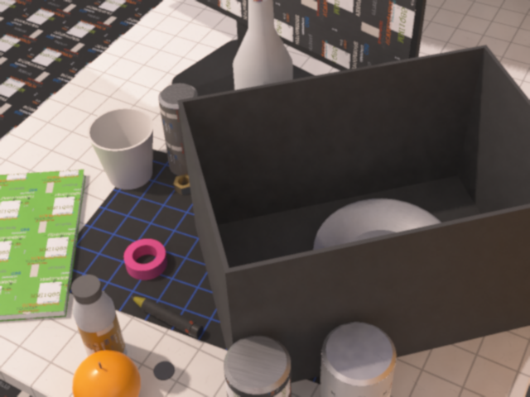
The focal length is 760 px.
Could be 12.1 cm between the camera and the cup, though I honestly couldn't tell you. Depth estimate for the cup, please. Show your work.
Actual size: about 11.3 cm
Edge pixels: (120, 107), (120, 188)
Size in pixels = 188 - 107 = 81 px
Depth = focal length * actual size / size in pixels = 760 * 11.3 / 81 = 106.0 cm
